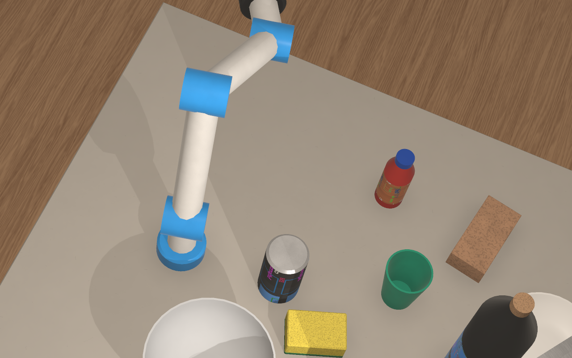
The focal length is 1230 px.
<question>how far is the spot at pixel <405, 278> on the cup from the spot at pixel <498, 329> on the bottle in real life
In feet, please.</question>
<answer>approx 1ft</answer>
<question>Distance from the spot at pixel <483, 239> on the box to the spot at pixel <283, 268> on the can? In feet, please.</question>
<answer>Straight line: 1.2ft.</answer>
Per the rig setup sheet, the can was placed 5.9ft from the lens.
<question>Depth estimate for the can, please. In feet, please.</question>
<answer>It's 5.9ft away.</answer>
